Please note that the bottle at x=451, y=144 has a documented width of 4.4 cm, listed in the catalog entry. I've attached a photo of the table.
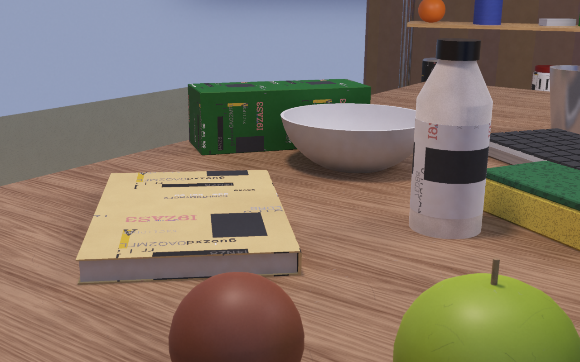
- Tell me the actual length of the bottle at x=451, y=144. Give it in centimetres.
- 12 cm
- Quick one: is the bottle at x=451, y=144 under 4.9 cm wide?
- Yes
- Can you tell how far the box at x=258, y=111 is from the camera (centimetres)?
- 63.2 cm
